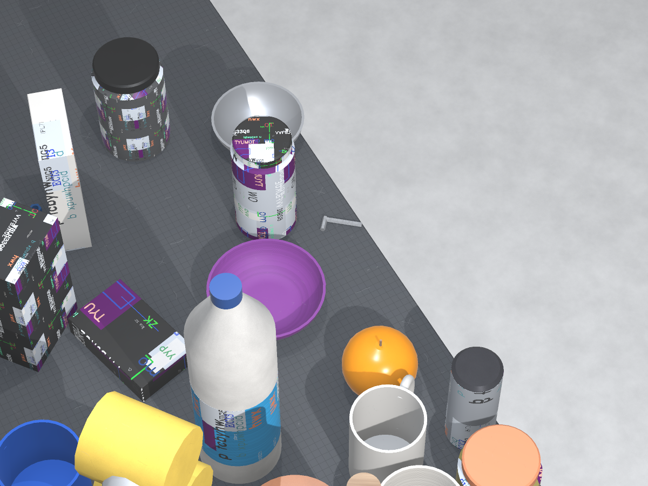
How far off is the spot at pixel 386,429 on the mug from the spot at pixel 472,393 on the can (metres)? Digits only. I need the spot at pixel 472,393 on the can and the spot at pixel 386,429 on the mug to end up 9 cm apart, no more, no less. 0.14
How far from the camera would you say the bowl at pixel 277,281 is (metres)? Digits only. 1.99
